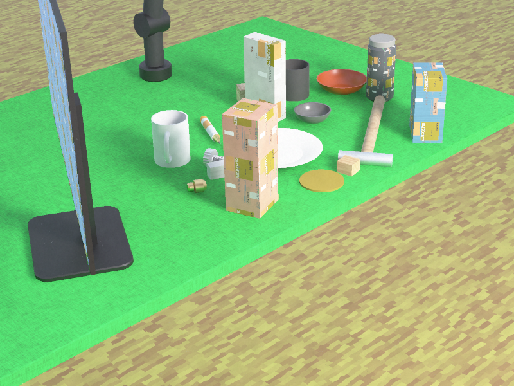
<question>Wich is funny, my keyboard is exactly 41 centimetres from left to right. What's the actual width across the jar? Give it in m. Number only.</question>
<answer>0.06</answer>
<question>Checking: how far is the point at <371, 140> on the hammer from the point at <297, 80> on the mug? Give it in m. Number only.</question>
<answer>0.31</answer>
